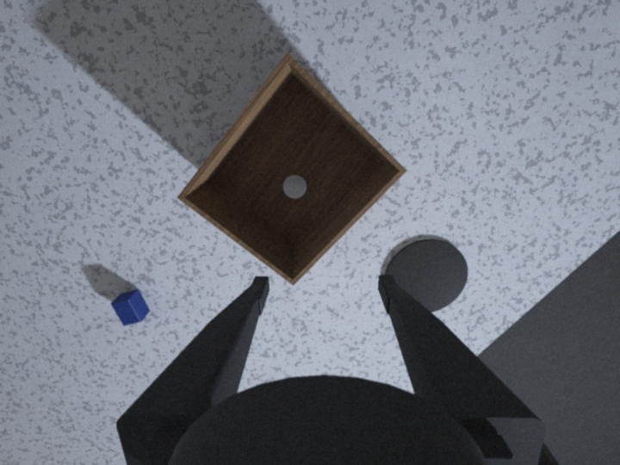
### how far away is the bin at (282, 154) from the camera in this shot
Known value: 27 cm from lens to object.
27 cm

